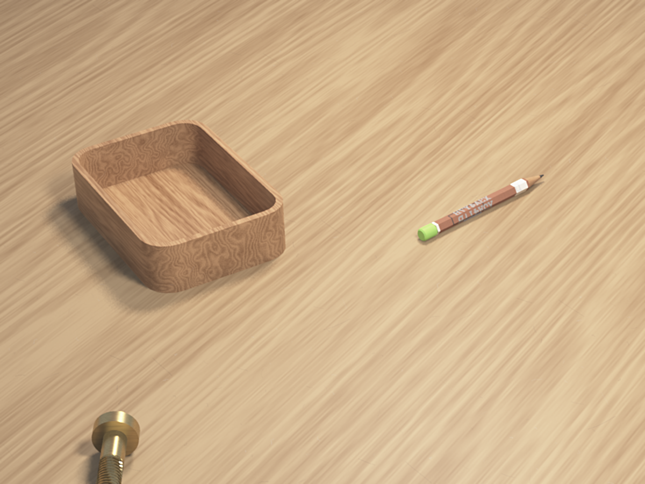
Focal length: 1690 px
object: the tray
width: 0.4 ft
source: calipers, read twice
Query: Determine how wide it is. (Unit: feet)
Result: 0.4 ft
